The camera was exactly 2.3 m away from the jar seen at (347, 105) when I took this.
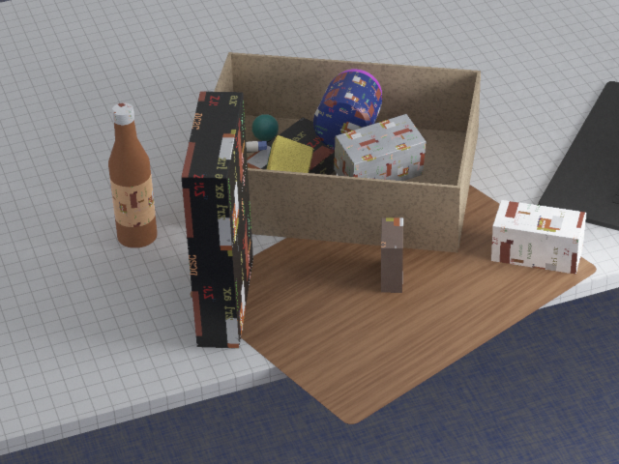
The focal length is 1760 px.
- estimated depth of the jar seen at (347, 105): 2.3 m
